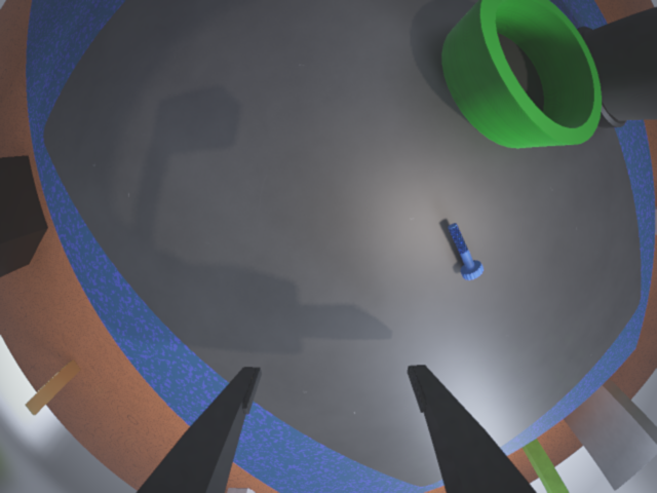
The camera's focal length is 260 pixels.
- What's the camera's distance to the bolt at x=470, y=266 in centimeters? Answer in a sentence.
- It's about 13.8 cm away.
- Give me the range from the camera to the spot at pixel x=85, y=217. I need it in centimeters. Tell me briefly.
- 14.2 cm from the camera.
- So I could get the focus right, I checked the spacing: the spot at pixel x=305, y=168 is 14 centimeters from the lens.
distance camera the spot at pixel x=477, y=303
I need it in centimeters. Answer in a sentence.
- It's 16.1 cm away.
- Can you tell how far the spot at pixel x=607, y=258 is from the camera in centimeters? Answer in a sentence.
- The camera is 15.2 cm from the spot at pixel x=607, y=258.
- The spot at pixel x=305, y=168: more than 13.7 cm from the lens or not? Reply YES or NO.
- YES
